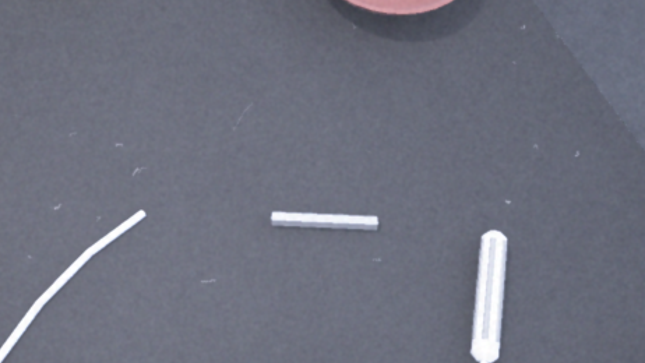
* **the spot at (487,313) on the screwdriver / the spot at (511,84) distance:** 15.6 centimetres
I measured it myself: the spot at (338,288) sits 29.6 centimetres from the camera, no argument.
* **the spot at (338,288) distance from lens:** 29.6 centimetres
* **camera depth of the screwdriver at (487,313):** 28.5 centimetres
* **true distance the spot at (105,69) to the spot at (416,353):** 22.7 centimetres
